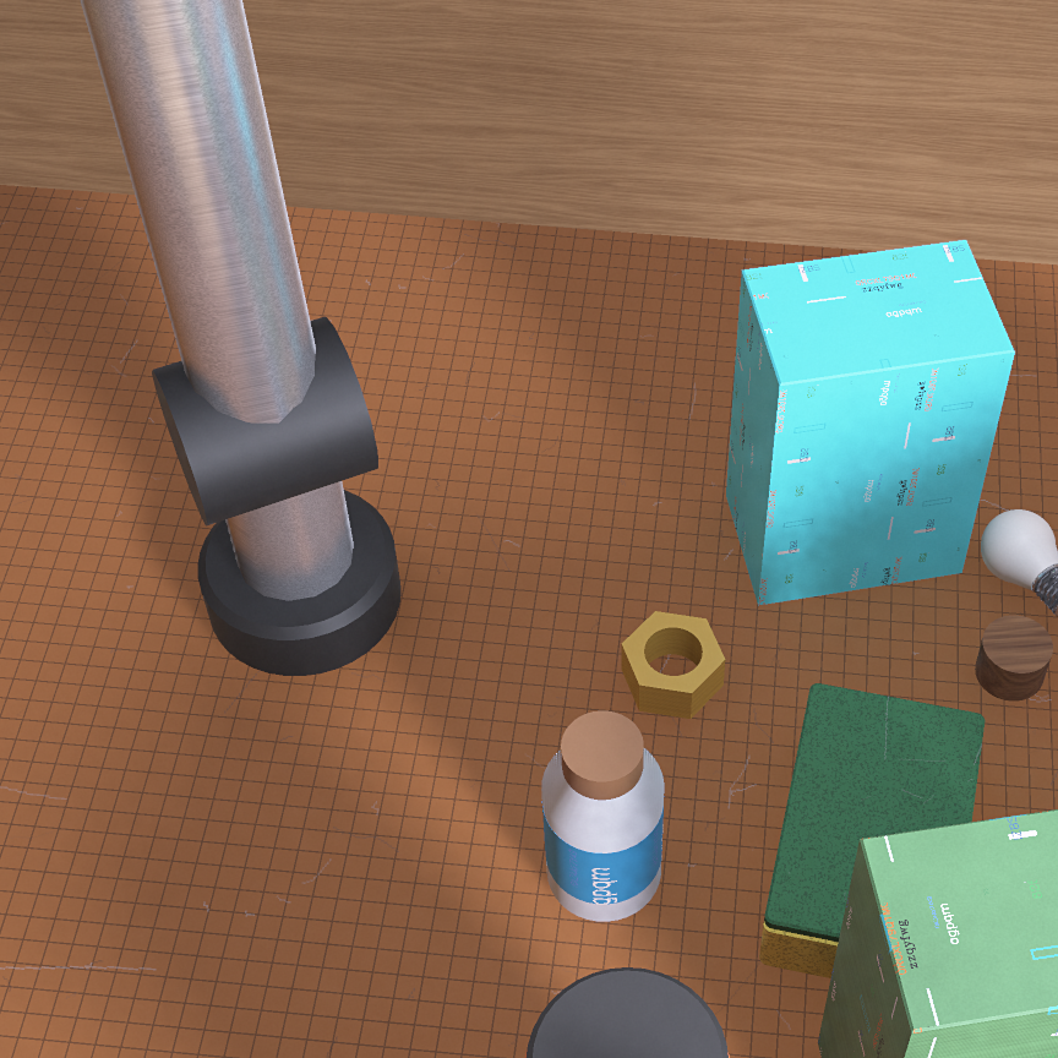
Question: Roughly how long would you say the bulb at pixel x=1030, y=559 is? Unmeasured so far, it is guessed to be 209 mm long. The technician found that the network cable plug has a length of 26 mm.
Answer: roughly 50 mm

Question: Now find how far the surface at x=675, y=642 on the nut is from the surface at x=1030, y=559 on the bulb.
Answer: roughly 159 mm

